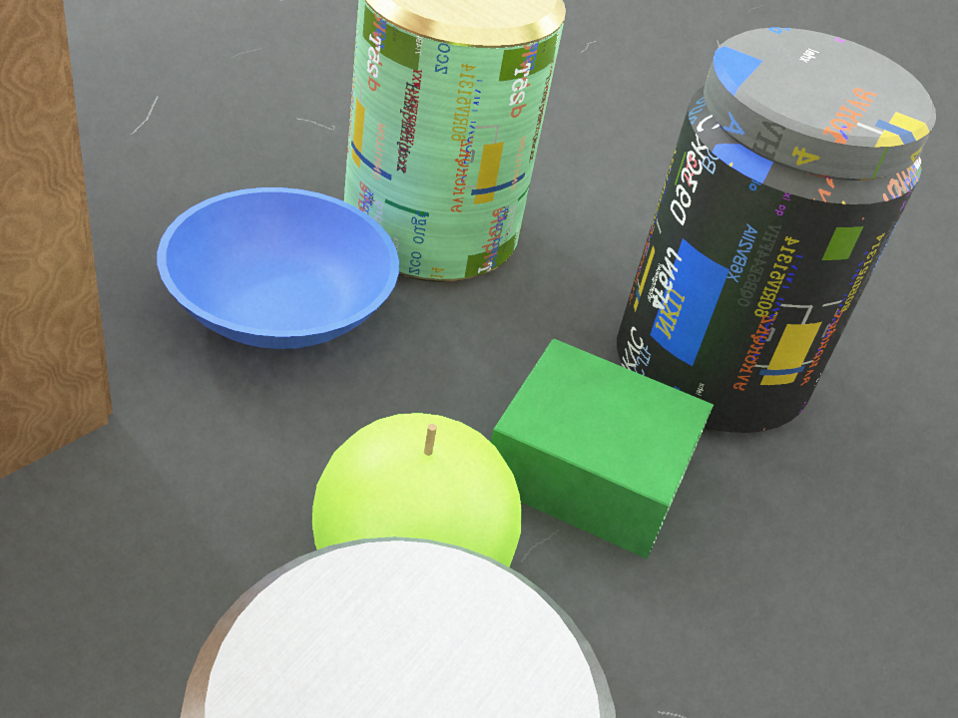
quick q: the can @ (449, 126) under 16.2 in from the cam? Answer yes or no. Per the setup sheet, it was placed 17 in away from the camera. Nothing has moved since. no
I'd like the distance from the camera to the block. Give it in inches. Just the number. 15.3
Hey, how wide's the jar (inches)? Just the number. 3.2
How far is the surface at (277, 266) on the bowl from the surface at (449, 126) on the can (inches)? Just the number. 4
